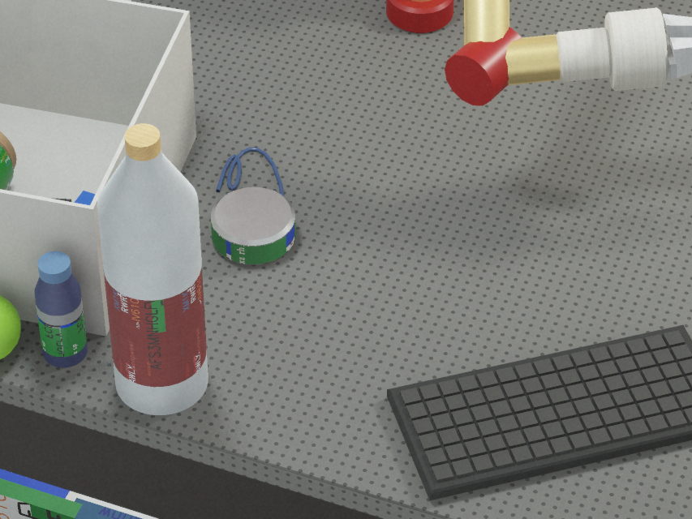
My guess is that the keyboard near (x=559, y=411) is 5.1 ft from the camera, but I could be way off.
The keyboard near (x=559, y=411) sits 6.4 ft from the camera.
